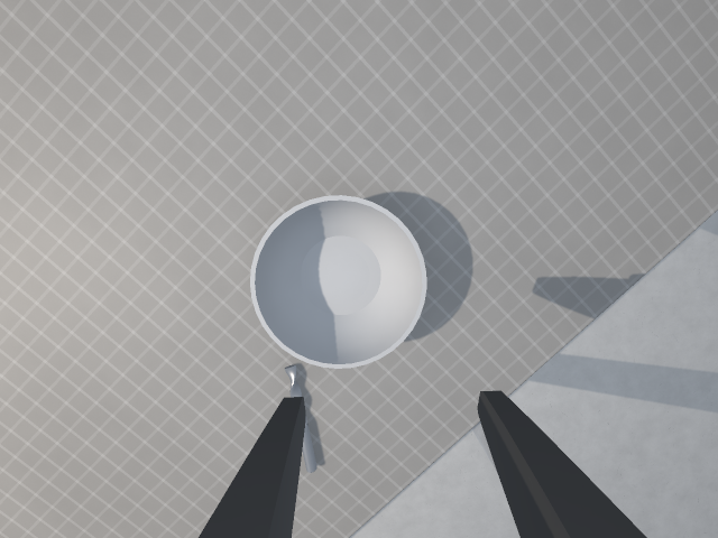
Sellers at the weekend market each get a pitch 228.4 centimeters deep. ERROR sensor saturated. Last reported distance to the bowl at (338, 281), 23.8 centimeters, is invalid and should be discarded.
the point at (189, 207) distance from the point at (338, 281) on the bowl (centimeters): 12.2
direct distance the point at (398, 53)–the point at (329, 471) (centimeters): 32.7
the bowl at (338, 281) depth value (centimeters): 24
